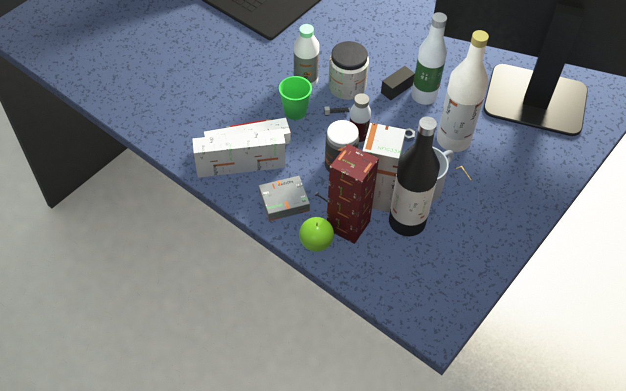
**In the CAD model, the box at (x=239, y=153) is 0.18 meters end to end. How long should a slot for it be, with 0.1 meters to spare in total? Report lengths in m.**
0.28 meters

